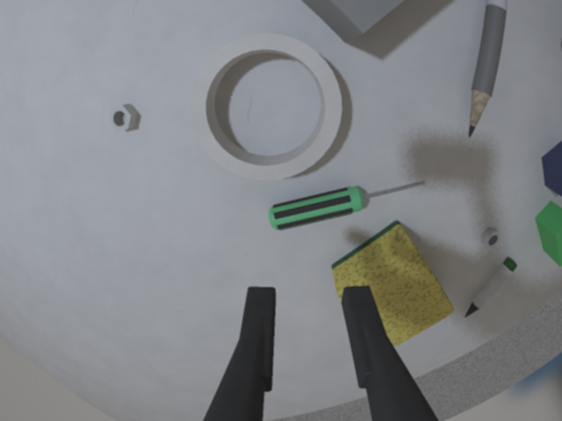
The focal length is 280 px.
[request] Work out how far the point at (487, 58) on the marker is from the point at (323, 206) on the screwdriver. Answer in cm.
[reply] They're about 17.5 centimeters apart.
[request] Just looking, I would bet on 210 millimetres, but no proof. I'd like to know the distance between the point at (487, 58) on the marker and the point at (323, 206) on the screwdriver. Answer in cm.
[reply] It's about 17.5 centimeters.
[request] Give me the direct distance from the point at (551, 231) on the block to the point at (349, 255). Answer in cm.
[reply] Roughly 23.1 centimeters.
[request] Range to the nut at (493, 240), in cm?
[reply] Its depth is about 23.2 centimeters.
